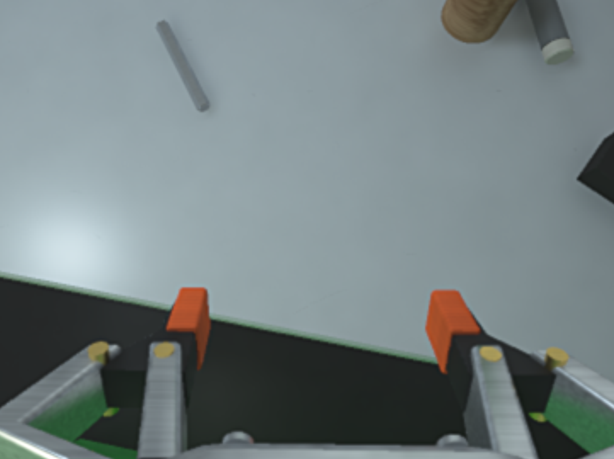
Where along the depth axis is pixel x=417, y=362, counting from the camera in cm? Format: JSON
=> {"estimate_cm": 117.7}
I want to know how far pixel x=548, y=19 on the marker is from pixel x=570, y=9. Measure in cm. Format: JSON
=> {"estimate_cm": 3.8}
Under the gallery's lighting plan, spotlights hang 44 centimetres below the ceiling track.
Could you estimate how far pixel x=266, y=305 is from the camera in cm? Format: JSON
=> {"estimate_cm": 29.7}
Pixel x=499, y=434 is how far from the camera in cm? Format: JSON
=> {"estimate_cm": 9.6}
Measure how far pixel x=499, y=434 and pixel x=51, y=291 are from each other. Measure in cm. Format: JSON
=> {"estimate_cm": 127.1}
